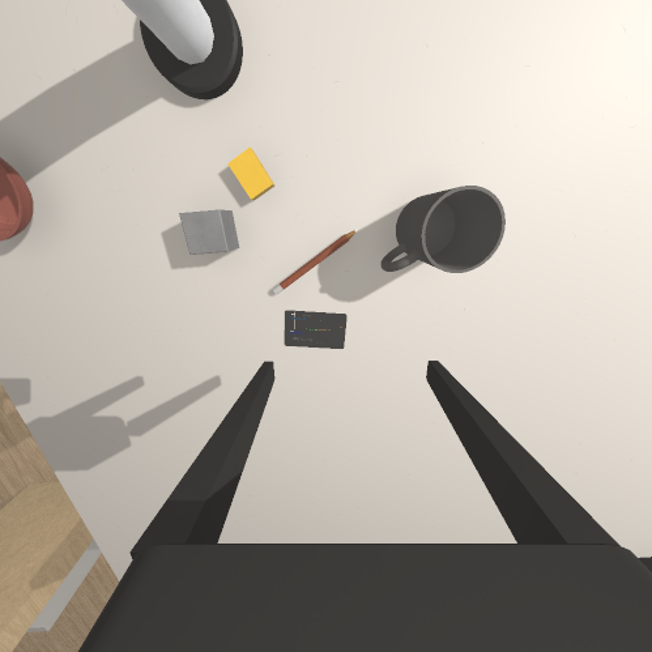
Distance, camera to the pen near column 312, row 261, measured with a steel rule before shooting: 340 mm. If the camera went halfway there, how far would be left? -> 170 mm.
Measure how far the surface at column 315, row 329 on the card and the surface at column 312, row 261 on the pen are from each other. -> 95 mm.
